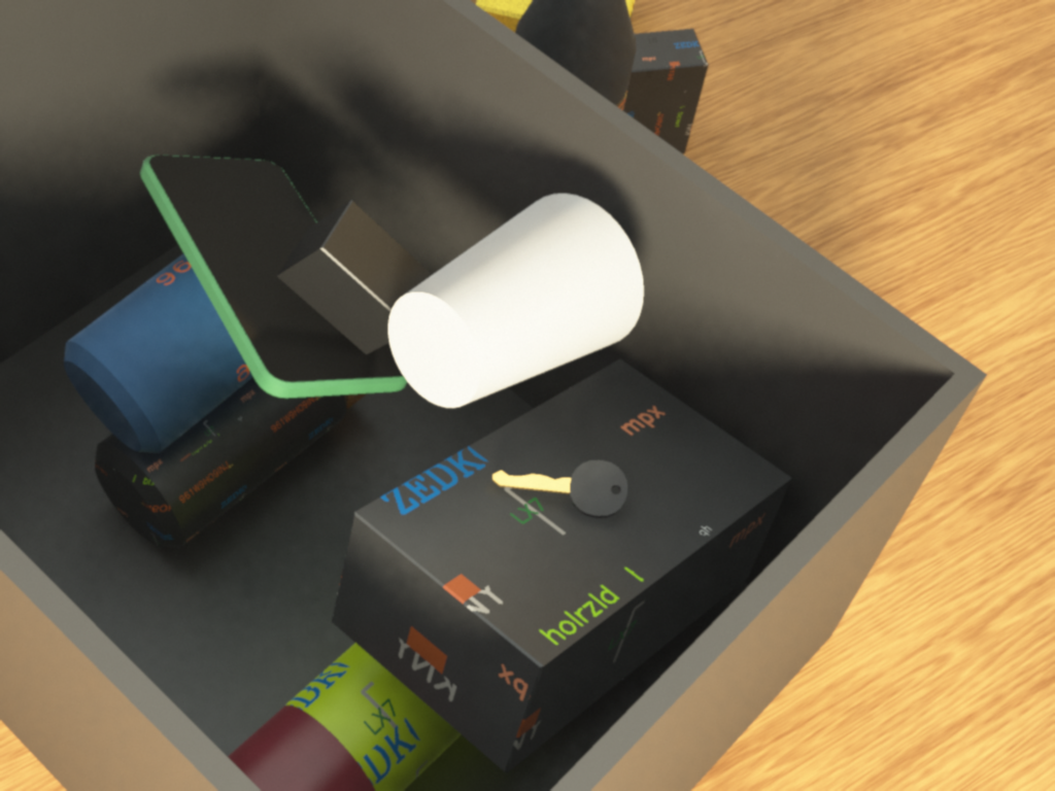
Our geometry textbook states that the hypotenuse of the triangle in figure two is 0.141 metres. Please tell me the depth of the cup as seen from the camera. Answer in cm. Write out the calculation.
True size ≈ 10.3 cm
Endpoints: (413, 387), (626, 236)
Size in the image = √((626 - 413)² + (387 - 236)²) = 261 px
Focal length ≈ 1590 px
Depth = focal length · true size / size in the image = 1590 · 10.3 / 261 = 62.7 cm
